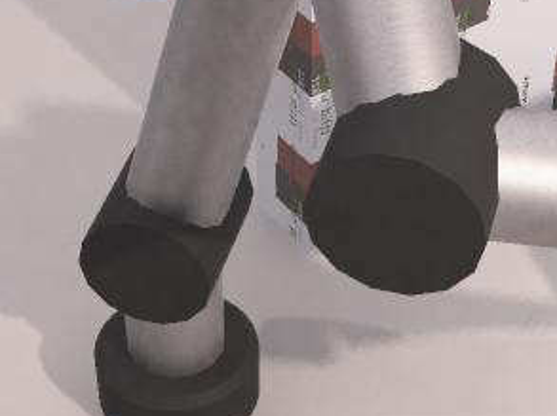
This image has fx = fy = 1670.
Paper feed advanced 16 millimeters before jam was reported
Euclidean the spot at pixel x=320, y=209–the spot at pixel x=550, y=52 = 389 millimeters
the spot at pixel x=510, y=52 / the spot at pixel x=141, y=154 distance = 251 millimeters
